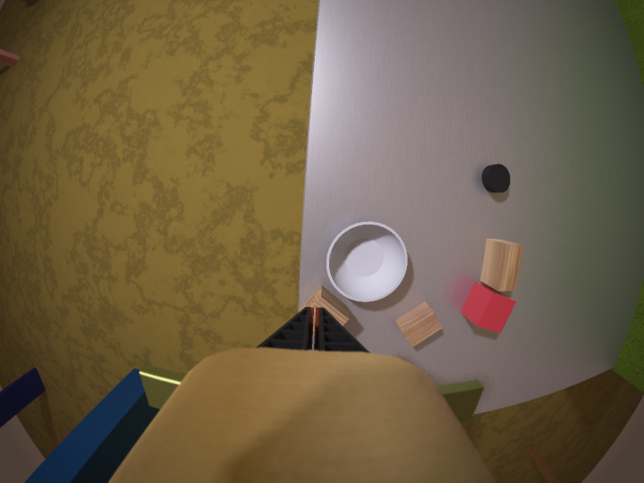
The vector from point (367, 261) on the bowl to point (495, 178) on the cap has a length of 202 millimeters.
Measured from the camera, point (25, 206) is 961 millimeters away.
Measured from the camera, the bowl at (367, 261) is 324 millimeters away.
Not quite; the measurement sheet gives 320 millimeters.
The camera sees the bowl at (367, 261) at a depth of 320 millimeters.
